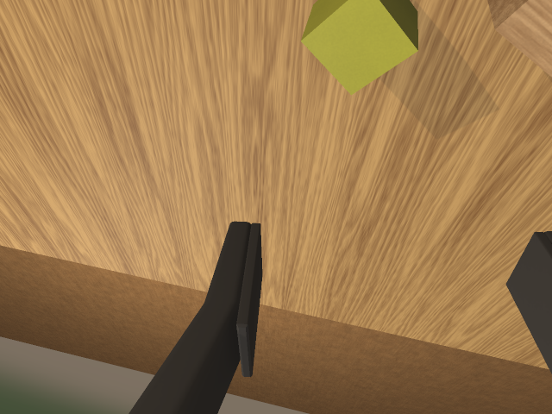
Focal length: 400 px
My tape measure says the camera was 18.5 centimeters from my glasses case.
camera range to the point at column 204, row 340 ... 7.7 centimeters.
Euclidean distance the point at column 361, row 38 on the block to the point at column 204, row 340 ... 11.2 centimeters.
